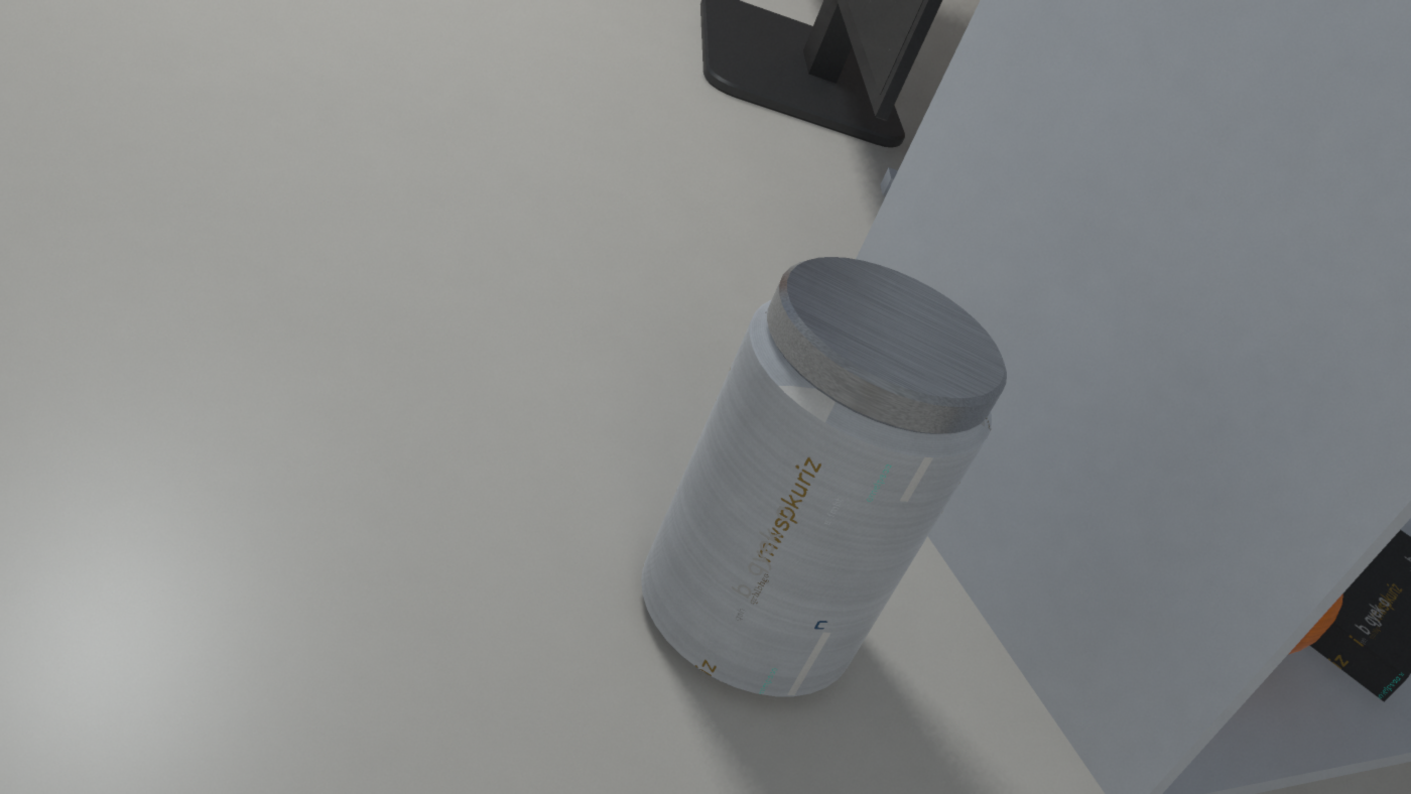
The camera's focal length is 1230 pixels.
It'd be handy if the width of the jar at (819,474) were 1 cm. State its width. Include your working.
Distance from the camera ≈ 42.1 cm
Opposite edges: (703, 429), (930, 530)
Size in pixels = √((930 - 703)² + (530 - 429)²) = 248 px
Physical size = distance from the camera × size in pixels / focal length = 42.1 × 248 / 1230 = 8.5 cm
